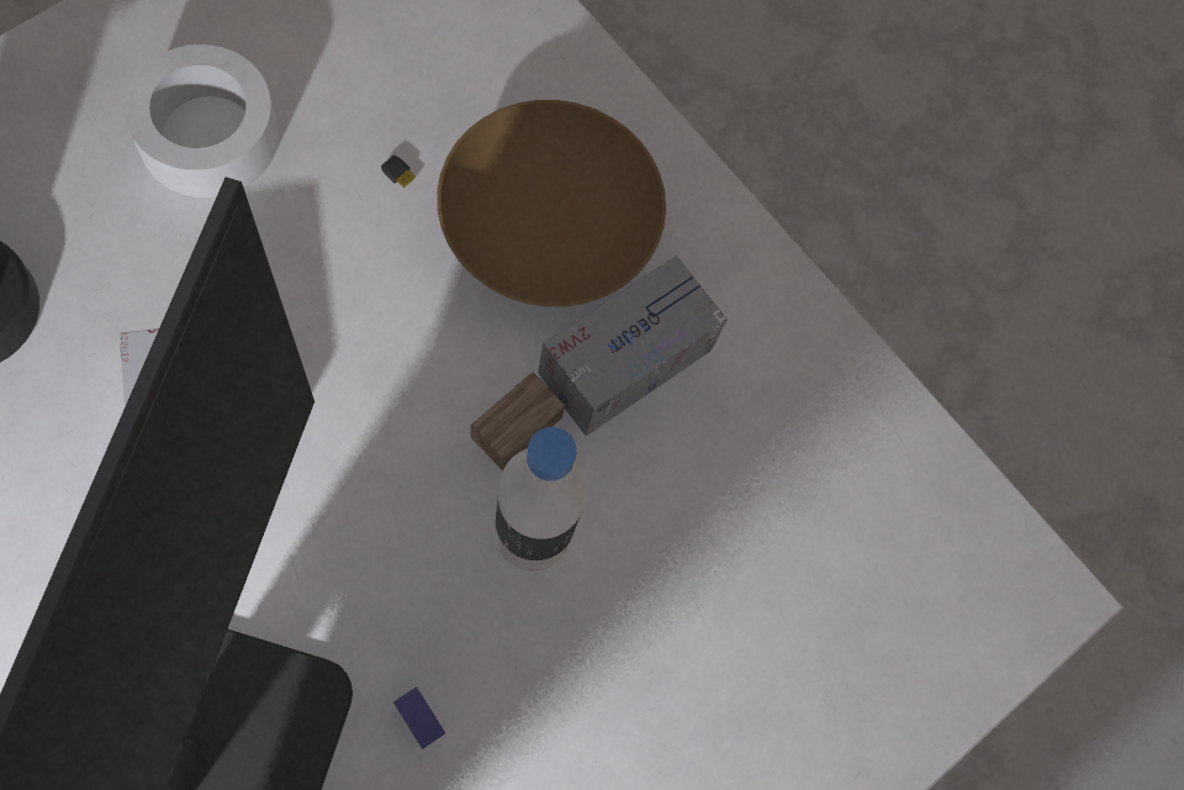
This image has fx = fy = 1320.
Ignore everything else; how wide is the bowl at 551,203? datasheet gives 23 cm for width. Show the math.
Physical size = 23.0 cm (your figure)
There's nothing to calculate: the width is 23.0 cm.
